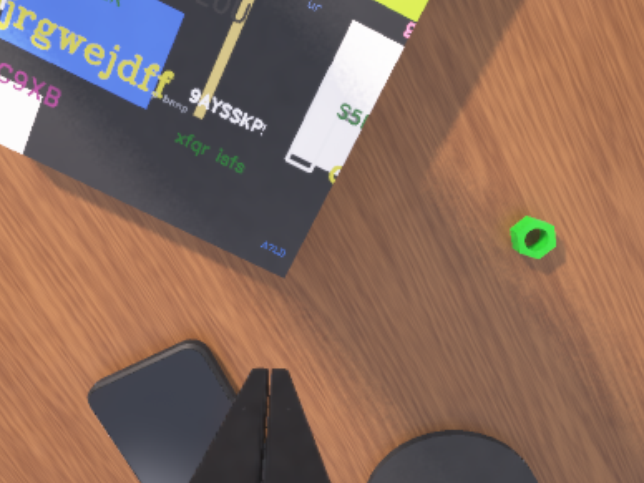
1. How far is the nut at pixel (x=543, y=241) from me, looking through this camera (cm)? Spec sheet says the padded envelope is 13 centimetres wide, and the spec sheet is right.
23 cm
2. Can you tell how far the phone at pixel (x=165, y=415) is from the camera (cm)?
24.7 cm
